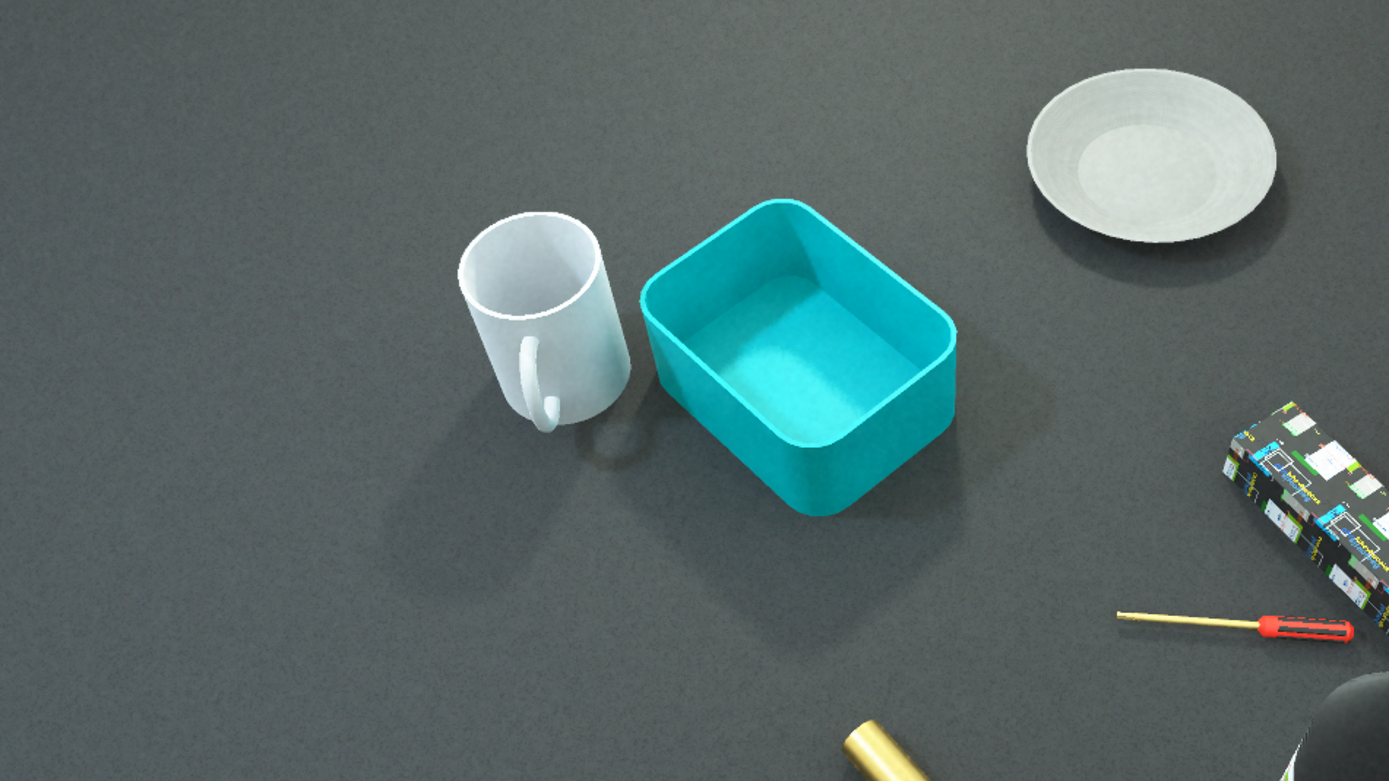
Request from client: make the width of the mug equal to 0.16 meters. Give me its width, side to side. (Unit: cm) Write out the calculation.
Distance ~ 90.9 cm
Opposite edges: (484, 343), (610, 293)
Size in the image = sqrt((610 - 484)**2 + (343 - 293)**2) = 136 px
Focal length ~ 1450 px
Actual size = distance * size in the image / focal length = 90.9 * 136 / 1450 = 8.5 cm
